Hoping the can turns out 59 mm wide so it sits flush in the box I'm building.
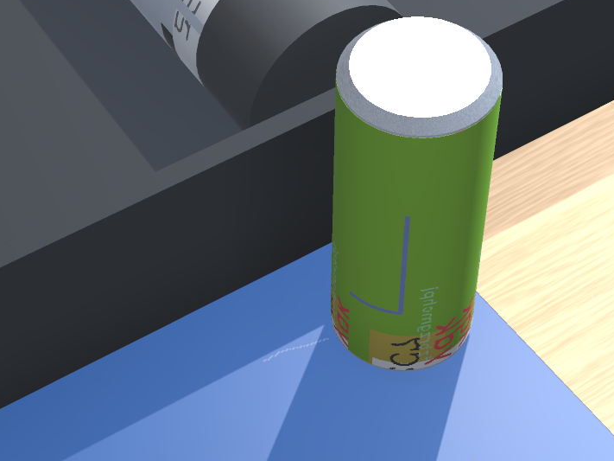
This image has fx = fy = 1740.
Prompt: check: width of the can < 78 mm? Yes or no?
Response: yes

